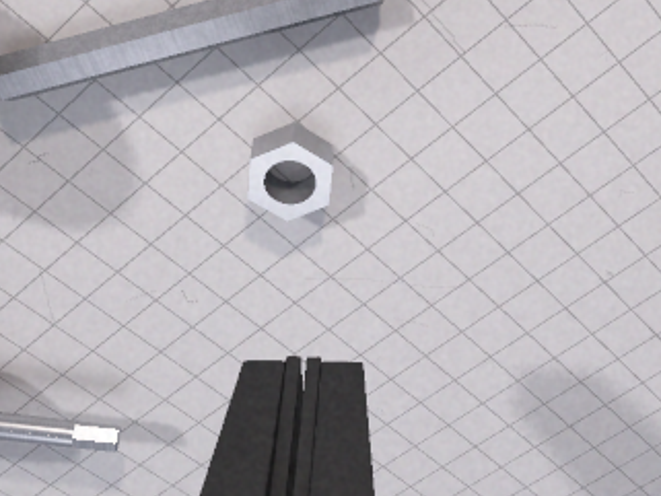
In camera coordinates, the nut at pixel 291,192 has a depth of 7.4 inches.
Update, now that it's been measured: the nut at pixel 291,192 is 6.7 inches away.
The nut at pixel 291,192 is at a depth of 6.7 inches.
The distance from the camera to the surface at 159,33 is 5.8 inches.
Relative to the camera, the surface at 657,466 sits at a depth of 8.7 inches.
